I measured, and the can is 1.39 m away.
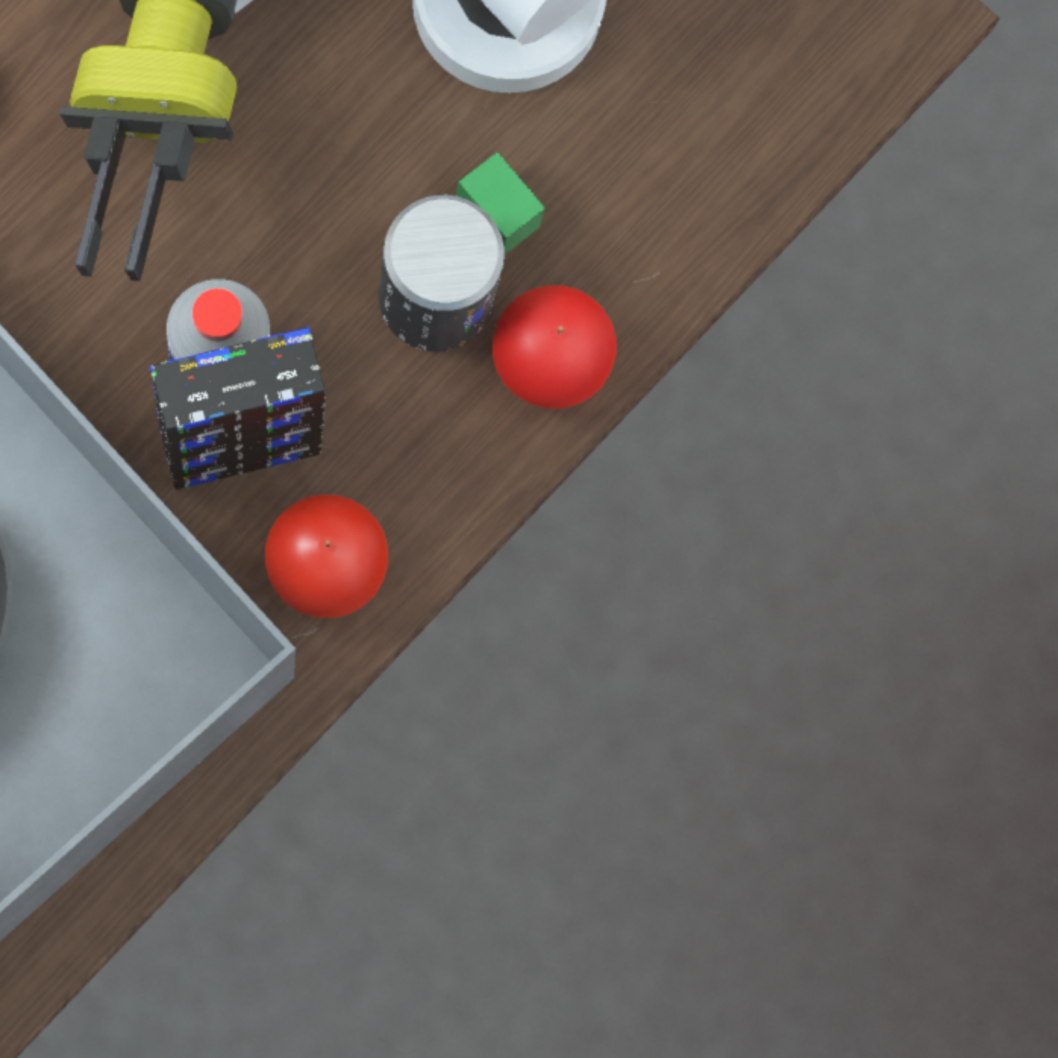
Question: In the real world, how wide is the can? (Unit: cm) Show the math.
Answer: Distance from the camera ≈ 139.0 cm (given)
Edges: (383, 259), (496, 287)
Span in pixels = √((496 − 383)² + (287 − 259)²) = 116 px
Focal length ≈ 3120 px
Real span = distance from the camera × span in pixels / focal length = 139.0 × 116 / 3120 = 5.2 cm
